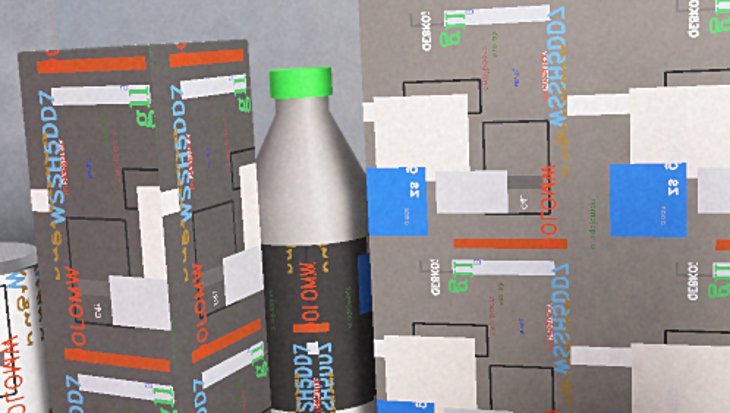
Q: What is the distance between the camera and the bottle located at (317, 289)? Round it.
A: 50cm
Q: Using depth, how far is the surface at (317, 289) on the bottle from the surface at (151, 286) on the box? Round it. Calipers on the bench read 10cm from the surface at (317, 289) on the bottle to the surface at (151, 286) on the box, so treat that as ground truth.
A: 10cm
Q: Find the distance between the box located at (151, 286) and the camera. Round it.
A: 48cm
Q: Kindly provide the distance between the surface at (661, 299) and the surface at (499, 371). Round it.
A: 8cm
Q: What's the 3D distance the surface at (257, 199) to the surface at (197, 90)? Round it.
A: 7cm
